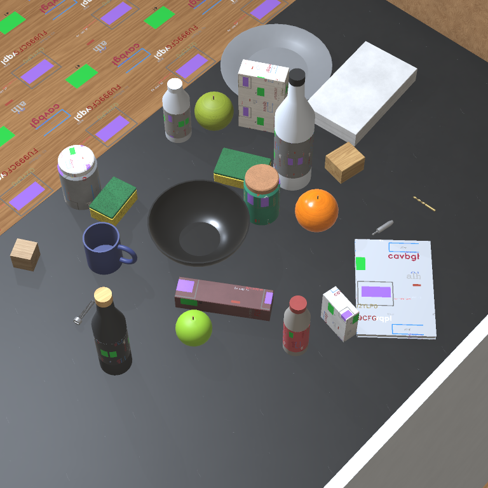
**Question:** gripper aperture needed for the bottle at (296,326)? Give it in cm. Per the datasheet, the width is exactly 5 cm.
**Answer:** 5 cm.

